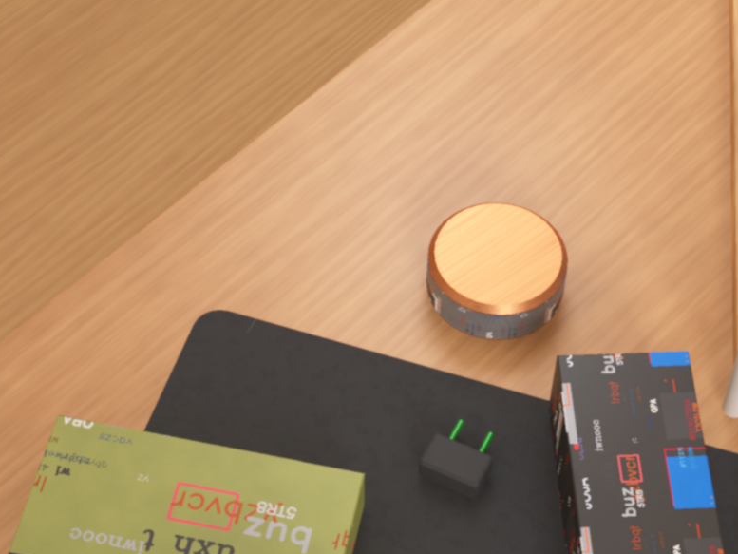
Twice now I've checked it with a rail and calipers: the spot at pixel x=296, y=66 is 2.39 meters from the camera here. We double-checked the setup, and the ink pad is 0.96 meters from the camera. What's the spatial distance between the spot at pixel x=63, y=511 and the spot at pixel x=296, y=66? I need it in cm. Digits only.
147
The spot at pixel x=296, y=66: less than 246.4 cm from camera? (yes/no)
yes
